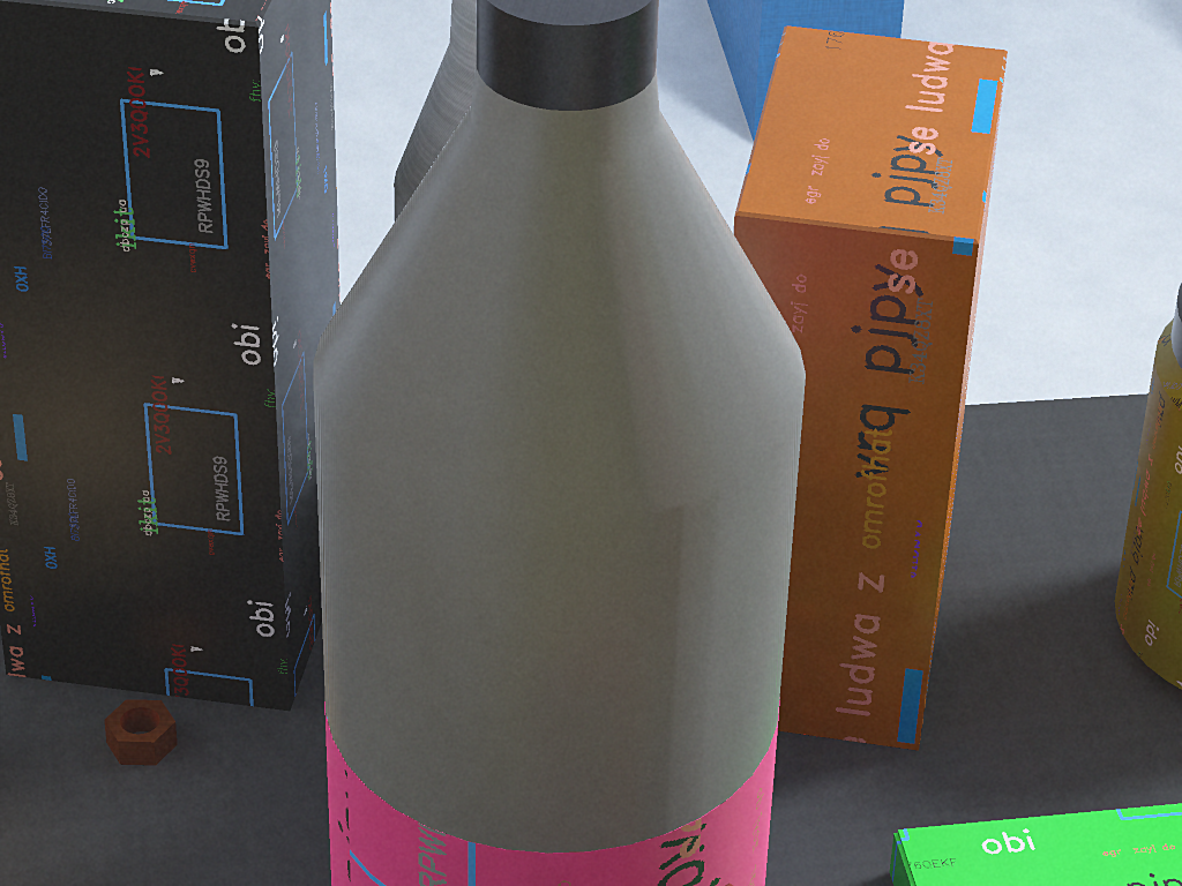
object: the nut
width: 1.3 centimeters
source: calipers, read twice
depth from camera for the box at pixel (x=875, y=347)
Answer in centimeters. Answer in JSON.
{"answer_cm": 53.9}
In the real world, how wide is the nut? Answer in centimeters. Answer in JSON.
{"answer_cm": 1.3}
